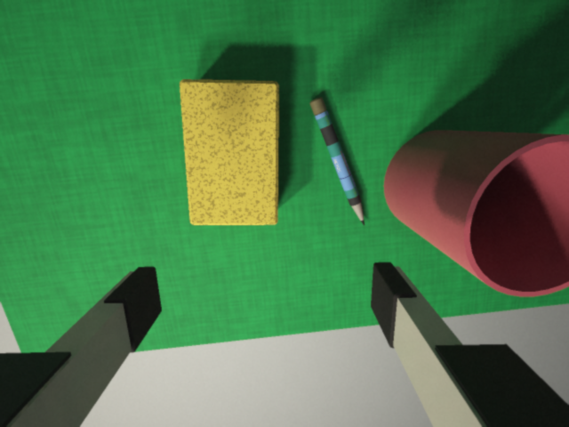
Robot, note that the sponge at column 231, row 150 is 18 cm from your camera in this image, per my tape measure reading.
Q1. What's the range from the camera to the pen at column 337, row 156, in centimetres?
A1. 20.6 cm.

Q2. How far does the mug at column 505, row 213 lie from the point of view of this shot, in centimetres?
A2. The depth is 19.5 cm.

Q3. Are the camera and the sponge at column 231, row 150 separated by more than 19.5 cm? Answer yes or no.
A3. no

